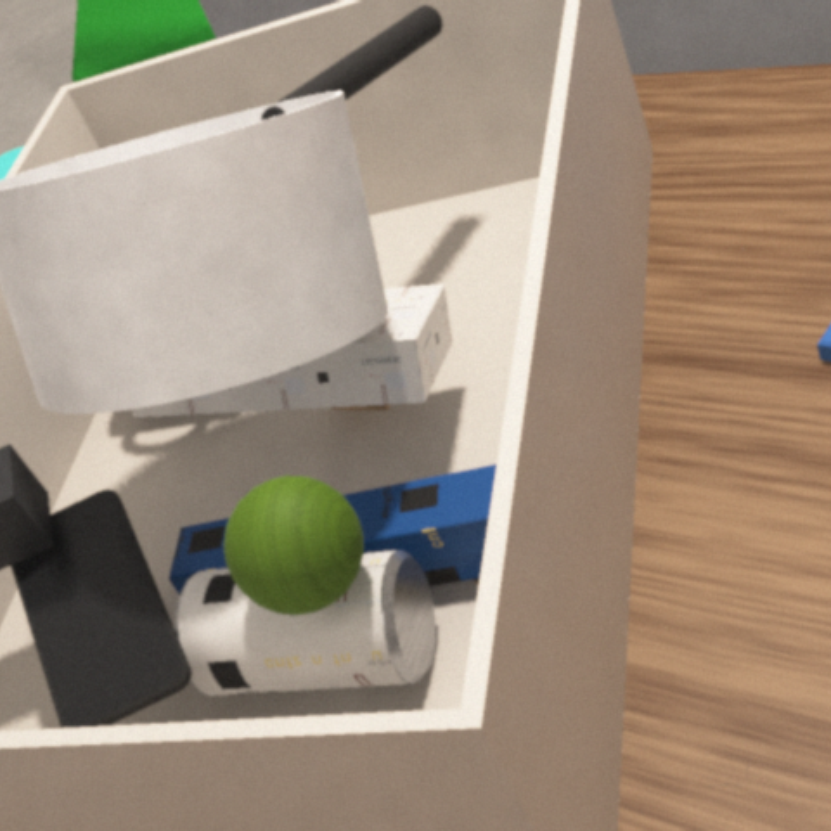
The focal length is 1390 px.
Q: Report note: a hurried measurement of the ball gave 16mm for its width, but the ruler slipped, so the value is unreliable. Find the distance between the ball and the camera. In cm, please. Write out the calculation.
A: Real size ~ 6.4 cm
Edge pixels: (225, 545), (362, 545)
Apparent size = 362 - 225 = 137 px
Depth = focal length * real size / apparent size = 1390 * 6.4 / 137 = 64.9 cm
